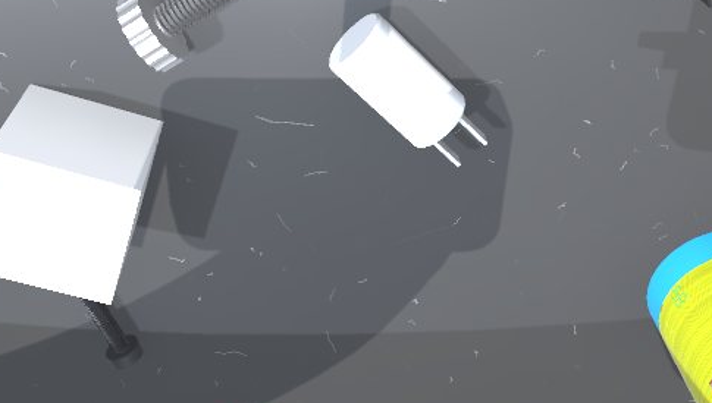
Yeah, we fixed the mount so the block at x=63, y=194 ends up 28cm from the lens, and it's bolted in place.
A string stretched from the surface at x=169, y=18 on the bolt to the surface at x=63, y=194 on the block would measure 7cm.
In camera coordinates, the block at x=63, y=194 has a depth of 28cm.
